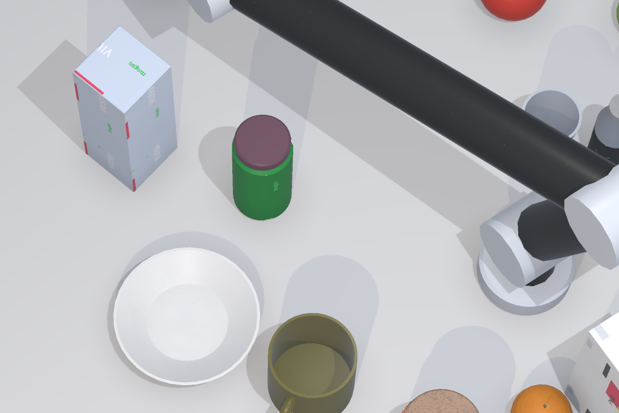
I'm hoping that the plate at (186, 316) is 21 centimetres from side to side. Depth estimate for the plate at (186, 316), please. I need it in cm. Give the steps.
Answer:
True span ≈ 15.3 cm
Edges: (113, 316), (259, 316)
Span in pixels = 259 - 113 = 146 px
Focal length ≈ 2300 px
Distance from the camera = focal length · true span / span in pixels = 2300 · 15.3 / 146 = 241.0 cm
